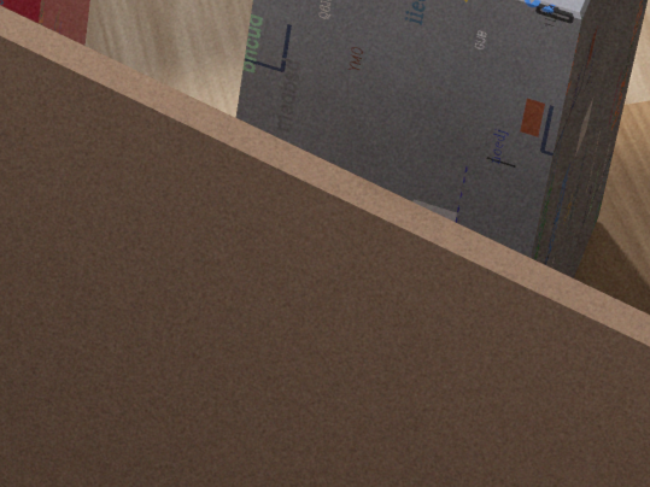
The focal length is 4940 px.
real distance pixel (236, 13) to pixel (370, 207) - 36cm
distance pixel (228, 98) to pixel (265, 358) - 30cm
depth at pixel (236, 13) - 126cm
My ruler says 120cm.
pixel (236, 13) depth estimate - 120cm
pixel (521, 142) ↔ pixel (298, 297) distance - 5cm
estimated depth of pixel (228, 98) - 118cm
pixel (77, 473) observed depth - 95cm
